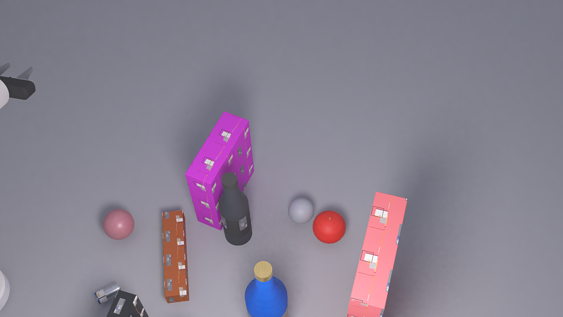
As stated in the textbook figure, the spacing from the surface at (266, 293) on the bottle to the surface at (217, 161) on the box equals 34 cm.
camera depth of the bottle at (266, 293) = 128.8 cm
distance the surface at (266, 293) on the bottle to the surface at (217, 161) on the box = 34 cm
